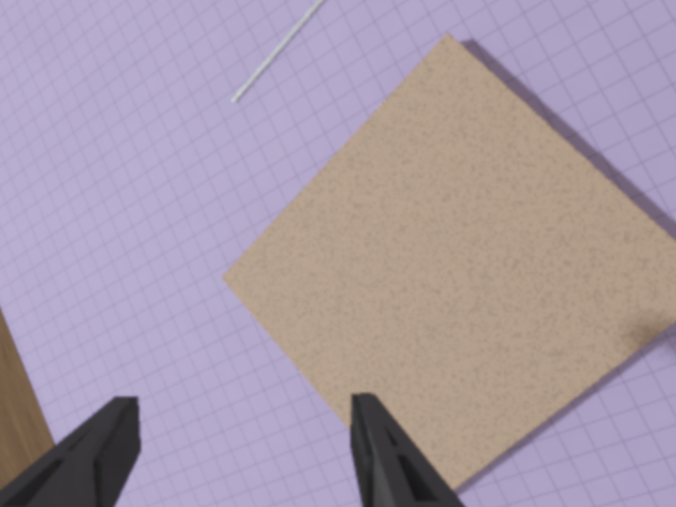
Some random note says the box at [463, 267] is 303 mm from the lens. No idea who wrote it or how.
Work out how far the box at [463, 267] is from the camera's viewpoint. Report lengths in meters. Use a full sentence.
The camera sees the box at [463, 267] at a depth of 0.335 metres.
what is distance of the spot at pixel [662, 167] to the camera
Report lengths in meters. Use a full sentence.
Relative to the camera, the spot at pixel [662, 167] sits at a depth of 0.324 metres.
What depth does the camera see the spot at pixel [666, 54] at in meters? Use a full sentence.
The spot at pixel [666, 54] has a depth from the camera of 0.32 metres.
